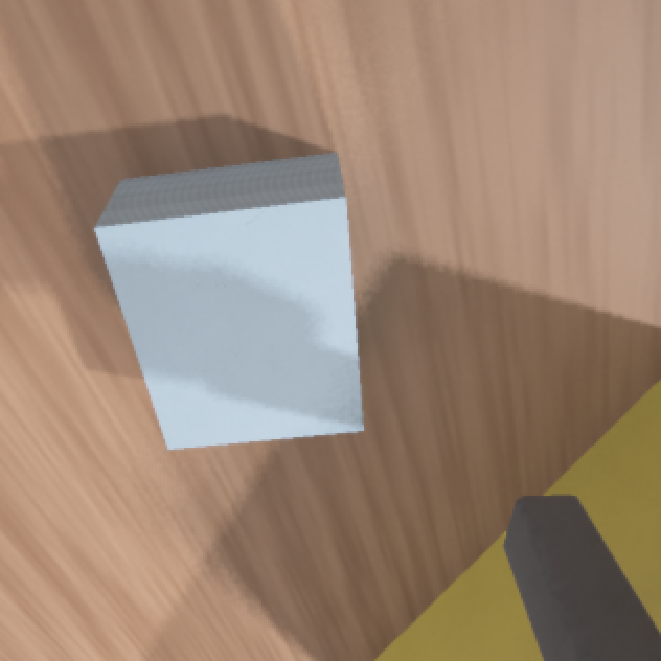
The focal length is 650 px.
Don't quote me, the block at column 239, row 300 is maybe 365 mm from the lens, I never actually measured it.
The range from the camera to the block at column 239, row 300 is 97 mm.
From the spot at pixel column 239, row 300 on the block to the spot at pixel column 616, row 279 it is 69 mm.
